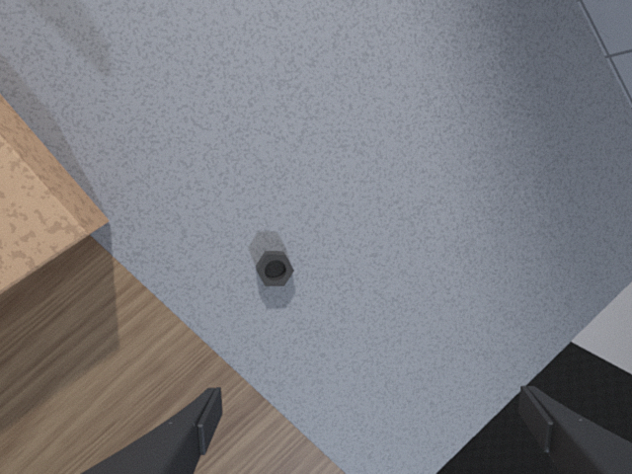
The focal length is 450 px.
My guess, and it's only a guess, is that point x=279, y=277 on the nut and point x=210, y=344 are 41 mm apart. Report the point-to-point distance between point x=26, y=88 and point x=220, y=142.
79 mm
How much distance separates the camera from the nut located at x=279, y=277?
224 mm
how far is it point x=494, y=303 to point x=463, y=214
59 mm
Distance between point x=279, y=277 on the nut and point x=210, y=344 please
48 mm
